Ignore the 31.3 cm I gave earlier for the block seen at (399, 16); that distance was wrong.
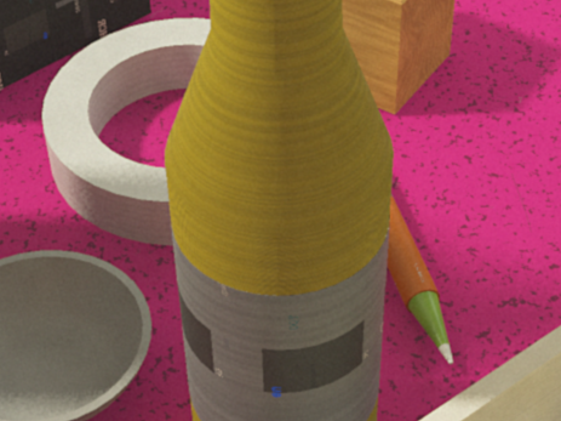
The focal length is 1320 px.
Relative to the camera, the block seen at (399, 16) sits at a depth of 52.5 cm.
